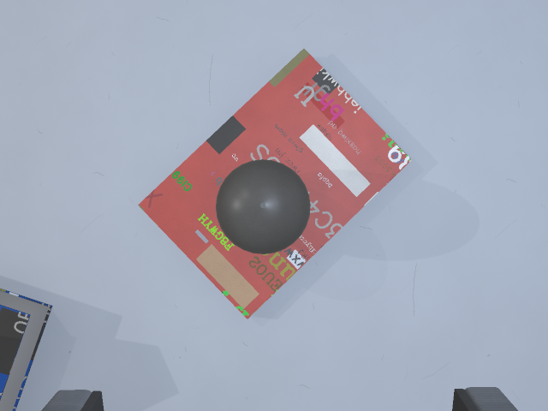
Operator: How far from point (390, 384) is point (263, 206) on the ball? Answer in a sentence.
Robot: I'd say 19.3 cm.
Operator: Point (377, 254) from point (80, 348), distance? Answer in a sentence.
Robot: It's about 25.2 cm.
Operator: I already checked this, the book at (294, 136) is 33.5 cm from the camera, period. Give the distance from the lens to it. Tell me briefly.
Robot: 33.5 cm.
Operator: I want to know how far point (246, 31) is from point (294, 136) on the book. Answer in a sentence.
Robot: It comes to 9.9 cm.
